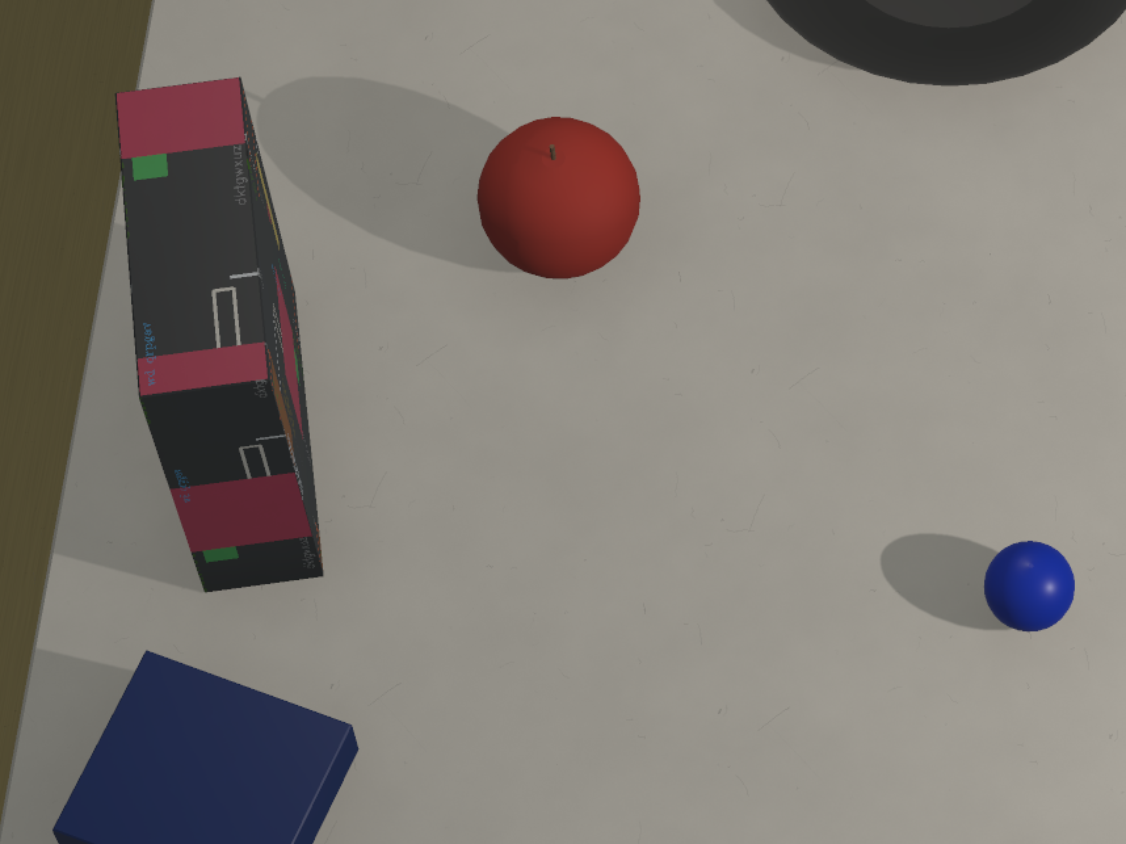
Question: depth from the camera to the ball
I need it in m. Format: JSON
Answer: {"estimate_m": 1.86}

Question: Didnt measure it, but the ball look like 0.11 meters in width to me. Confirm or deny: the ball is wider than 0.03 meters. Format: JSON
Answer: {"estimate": true}

